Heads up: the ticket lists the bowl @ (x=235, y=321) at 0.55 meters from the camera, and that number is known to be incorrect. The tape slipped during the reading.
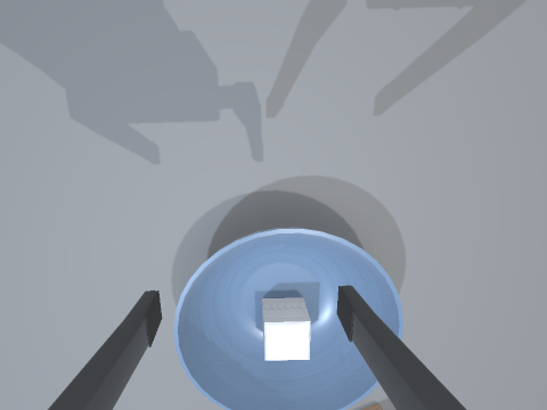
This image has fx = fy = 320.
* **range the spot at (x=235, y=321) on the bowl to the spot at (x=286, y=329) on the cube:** 0.056 meters
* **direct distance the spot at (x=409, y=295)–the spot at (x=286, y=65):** 0.219 meters
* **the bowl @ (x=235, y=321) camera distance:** 0.275 meters
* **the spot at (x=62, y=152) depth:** 0.229 meters
